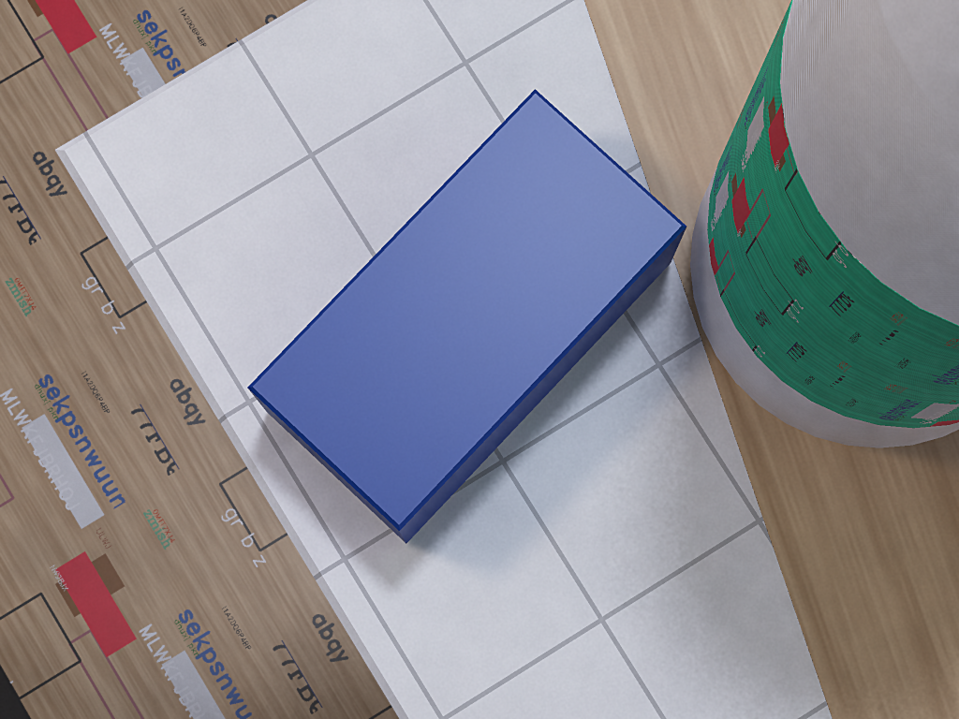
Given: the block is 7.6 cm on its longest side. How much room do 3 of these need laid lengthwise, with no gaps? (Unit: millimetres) It works out to 228 mm.
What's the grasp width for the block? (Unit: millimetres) 42 mm
